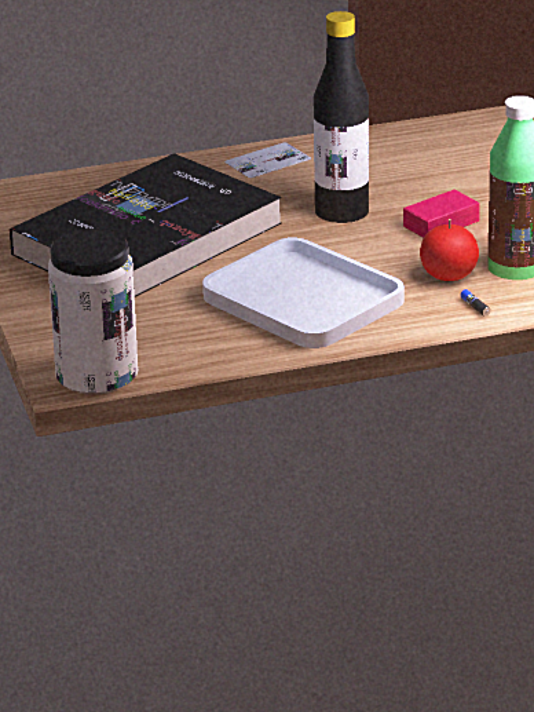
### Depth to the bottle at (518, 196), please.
Approximately 8.6 feet

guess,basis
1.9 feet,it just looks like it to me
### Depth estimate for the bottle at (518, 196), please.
Approximately 8.6 feet

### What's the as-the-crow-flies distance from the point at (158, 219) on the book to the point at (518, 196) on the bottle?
Approximately 1.3 feet

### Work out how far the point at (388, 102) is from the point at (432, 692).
Approximately 5 feet

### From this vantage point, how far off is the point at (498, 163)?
Approximately 8.6 feet

